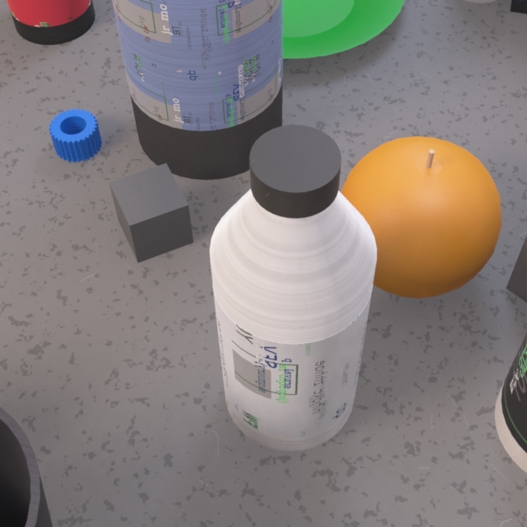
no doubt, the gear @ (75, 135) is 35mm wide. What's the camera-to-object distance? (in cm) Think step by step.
Physical size = 3.5 cm (as stated)
Opposite edges: (52, 142), (98, 128)
Size in the image = √((98 - 52)² + (142 - 128)²) = 48 px
Focal length ≈ 840 px
Depth = focal length × physical size / size in the image = 840 × 3.5 / 48 = 61.2 cm
